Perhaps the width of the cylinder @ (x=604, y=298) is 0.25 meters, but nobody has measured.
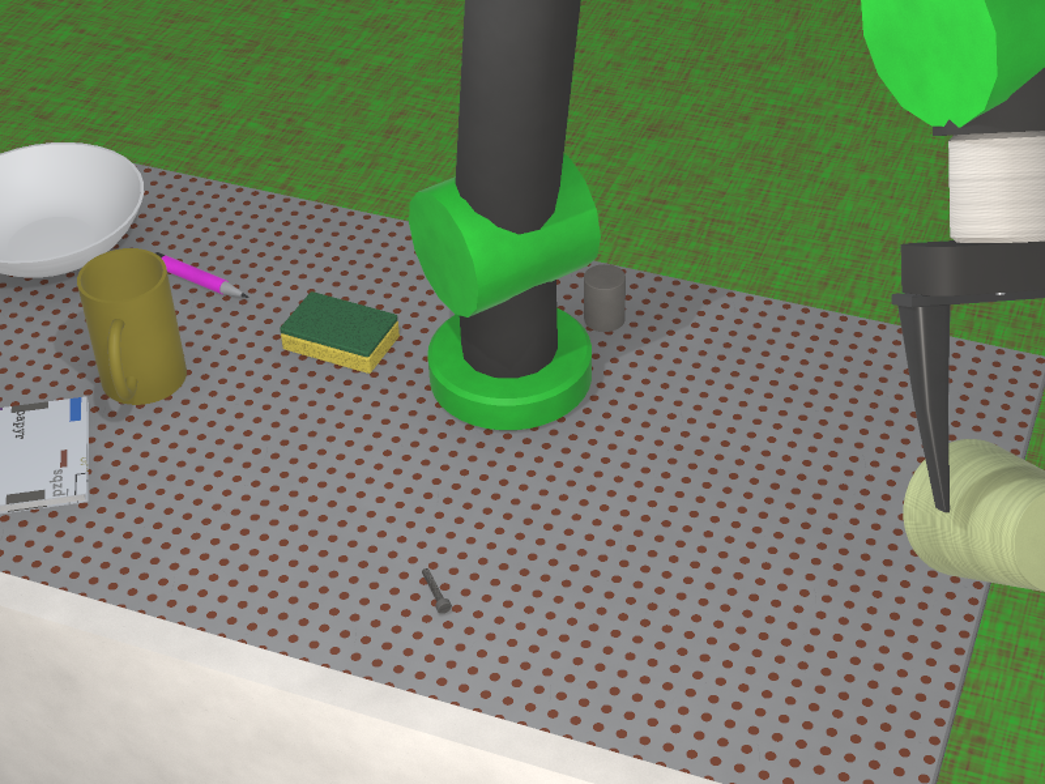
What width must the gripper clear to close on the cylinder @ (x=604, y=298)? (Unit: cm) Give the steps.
Distance ≈ 158.9 cm
Endpoints: (584, 297), (625, 297)
Apparent size = 625 - 584 = 41 px
Focal length ≈ 1850 px
Physical size = distance · apparent size / focal length = 158.9 · 41 / 1850 = 3.5 cm
